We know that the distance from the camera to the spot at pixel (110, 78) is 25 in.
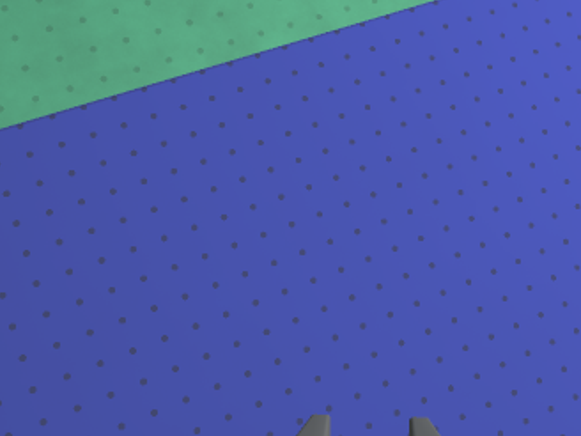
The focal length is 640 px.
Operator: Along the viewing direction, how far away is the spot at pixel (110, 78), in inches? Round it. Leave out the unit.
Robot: 25
